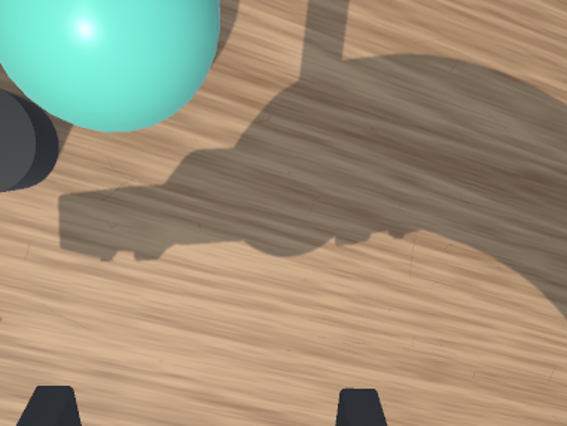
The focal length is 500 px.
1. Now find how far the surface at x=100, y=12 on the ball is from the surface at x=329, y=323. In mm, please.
144 mm.
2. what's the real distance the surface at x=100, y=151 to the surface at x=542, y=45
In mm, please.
181 mm.
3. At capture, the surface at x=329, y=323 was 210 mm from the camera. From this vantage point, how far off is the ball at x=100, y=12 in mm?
120 mm.
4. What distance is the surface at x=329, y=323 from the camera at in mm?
210 mm.
